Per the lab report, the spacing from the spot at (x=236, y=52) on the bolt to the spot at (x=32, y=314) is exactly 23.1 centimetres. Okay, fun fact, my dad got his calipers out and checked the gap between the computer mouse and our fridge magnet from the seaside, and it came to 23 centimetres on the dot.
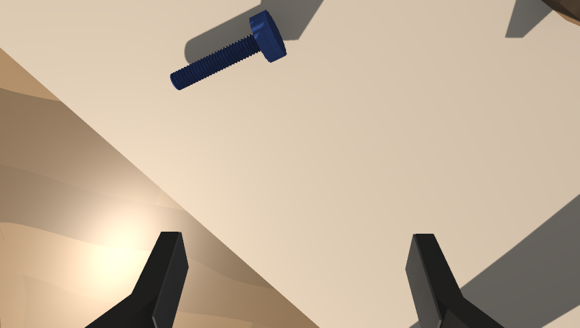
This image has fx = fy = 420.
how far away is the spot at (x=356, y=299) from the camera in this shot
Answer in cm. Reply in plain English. 26.2 centimeters.
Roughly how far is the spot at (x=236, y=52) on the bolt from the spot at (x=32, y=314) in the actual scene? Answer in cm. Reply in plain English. That's given as 23.1 centimeters.
